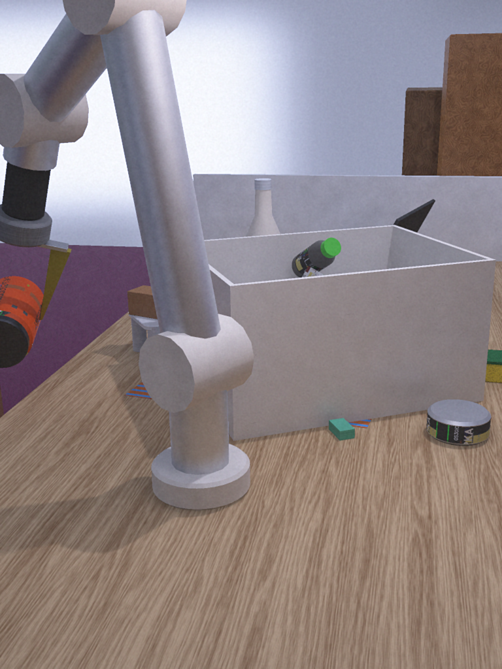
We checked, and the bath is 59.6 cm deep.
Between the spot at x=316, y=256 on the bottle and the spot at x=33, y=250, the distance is 518.8 cm.
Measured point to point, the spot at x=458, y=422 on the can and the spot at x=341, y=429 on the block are 15.6 cm apart.
